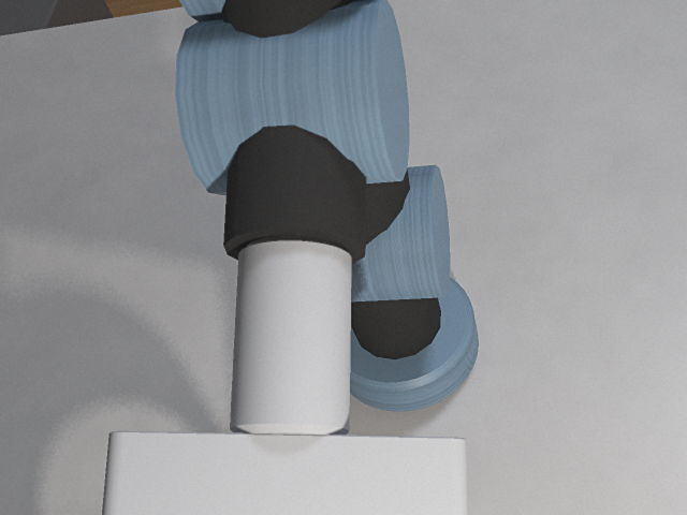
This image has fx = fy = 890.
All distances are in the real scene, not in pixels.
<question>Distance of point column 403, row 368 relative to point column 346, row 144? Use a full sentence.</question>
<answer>A string stretched from point column 346, row 144 to point column 403, row 368 would measure 0.25 m.</answer>
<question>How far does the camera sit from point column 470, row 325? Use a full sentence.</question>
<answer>Point column 470, row 325 sits 0.59 m from the camera.</answer>
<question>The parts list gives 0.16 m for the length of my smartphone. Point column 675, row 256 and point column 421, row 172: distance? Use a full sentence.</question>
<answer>From point column 675, row 256 to point column 421, row 172 it is 0.23 m.</answer>
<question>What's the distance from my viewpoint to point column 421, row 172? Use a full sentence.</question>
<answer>In camera coordinates, point column 421, row 172 has a depth of 0.51 m.</answer>
